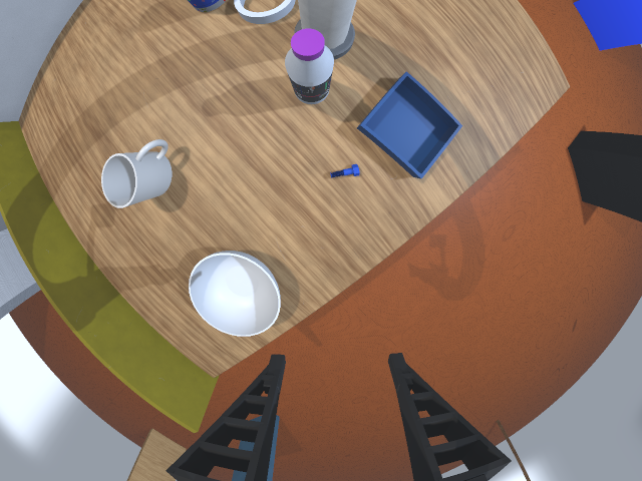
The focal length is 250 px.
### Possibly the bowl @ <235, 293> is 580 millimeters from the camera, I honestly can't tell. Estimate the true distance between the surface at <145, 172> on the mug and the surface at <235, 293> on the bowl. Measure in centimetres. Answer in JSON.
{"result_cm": 25.4}

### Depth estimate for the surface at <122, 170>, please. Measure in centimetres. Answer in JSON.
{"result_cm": 30.8}

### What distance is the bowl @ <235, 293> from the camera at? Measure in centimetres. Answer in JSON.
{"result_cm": 42.6}

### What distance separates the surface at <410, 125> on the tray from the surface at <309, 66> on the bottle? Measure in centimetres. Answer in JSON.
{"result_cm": 20.4}

